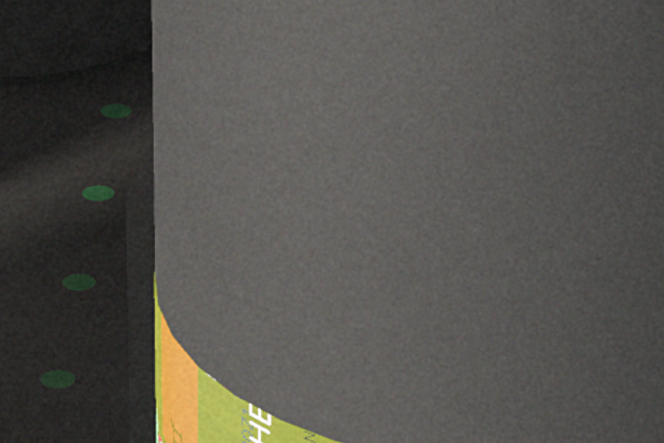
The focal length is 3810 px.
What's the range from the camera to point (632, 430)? The depth is 14.7 inches.
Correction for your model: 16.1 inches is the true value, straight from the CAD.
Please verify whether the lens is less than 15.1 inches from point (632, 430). nope
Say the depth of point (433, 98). That's 15.4 inches.
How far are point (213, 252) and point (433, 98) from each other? 1.5 inches
